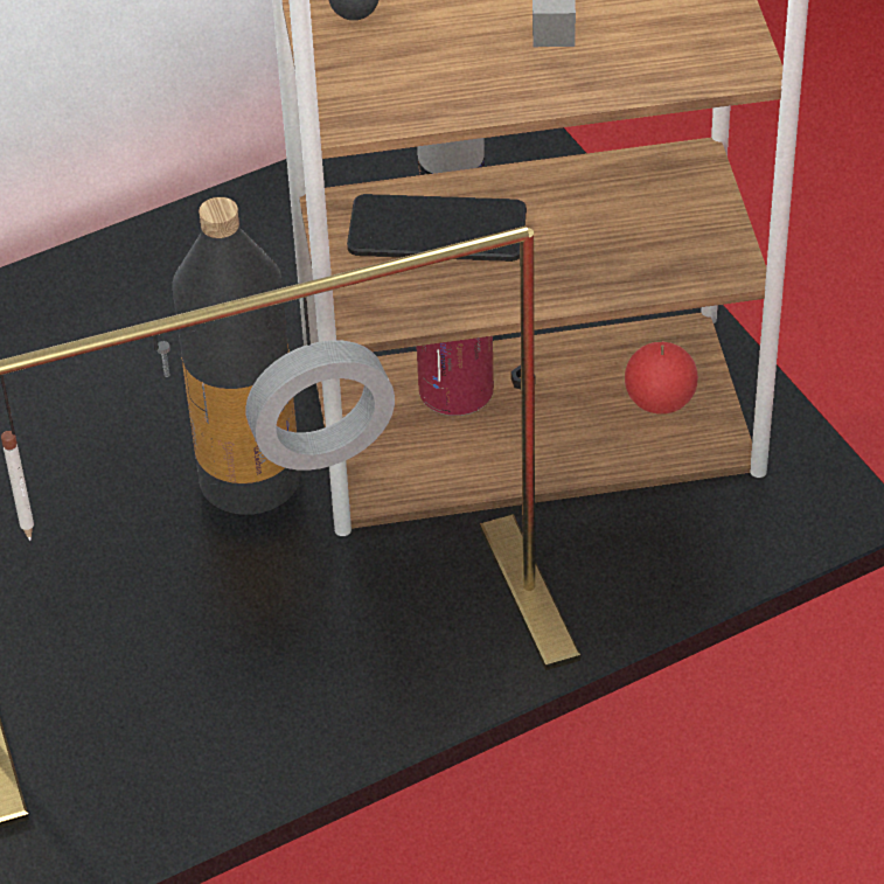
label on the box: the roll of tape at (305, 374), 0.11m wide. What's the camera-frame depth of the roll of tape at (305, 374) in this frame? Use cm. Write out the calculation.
Physical size = 11.0 cm (as stated)
Edges: (255, 437), (384, 372)
Size in pixels = sqrt((384 - 255)^2 + (437 - 372)^2) = 144 px
Focal length: about 2740 px
Depth = focal length * physical size / size in pixels = 2740 * 11.0 / 144 = 209.3 cm
